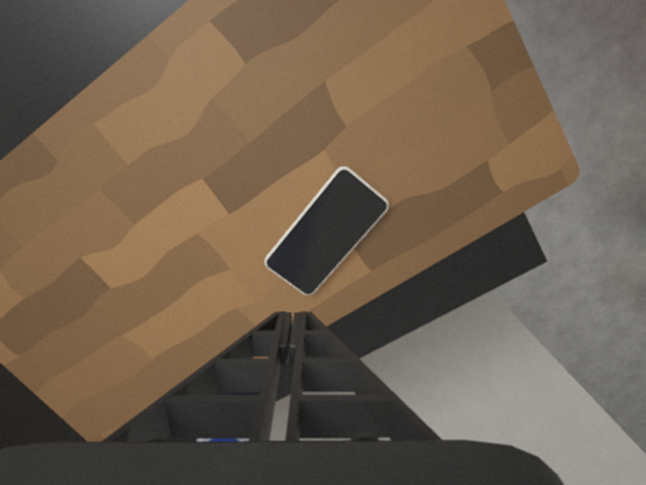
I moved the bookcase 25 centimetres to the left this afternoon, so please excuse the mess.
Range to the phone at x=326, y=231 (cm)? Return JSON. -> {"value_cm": 39.7}
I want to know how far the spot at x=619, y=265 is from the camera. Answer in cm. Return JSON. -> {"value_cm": 133.6}
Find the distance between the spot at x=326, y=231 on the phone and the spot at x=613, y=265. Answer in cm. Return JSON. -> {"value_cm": 141.2}
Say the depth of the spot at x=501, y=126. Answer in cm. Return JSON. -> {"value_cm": 36.8}
